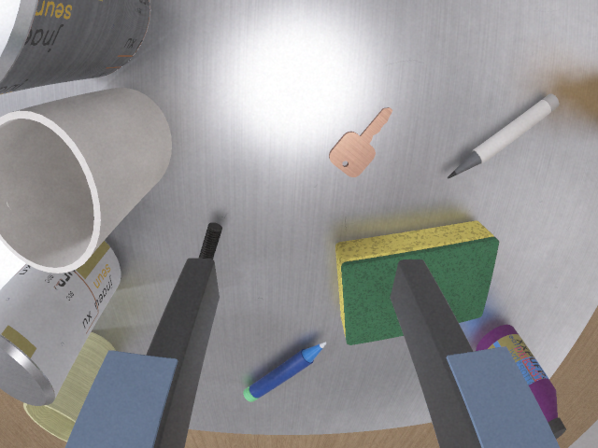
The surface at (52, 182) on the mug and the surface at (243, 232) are 13 centimetres apart.
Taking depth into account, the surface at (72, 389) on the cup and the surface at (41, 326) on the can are 11.2 centimetres apart.
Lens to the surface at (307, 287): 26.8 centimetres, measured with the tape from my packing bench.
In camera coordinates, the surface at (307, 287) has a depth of 26.8 centimetres.
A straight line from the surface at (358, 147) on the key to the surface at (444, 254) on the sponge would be 9.7 centimetres long.
